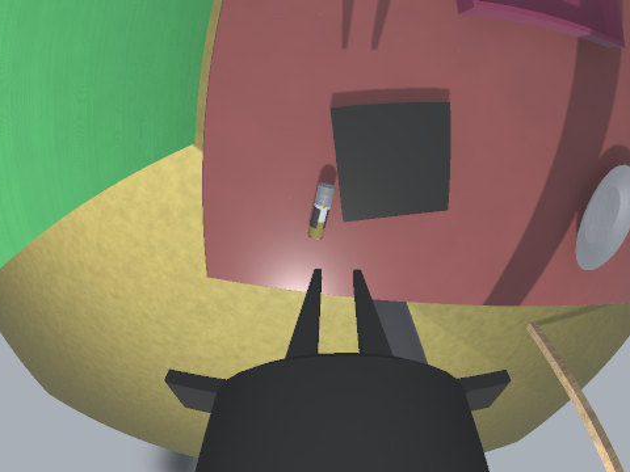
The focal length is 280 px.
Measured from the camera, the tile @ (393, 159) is 8.4 in away.
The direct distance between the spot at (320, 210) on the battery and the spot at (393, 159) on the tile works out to 2.9 in.
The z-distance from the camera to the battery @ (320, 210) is 9.2 in.
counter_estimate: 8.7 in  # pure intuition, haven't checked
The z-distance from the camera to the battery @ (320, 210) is 9.2 in.
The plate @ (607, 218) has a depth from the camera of 9.2 in.
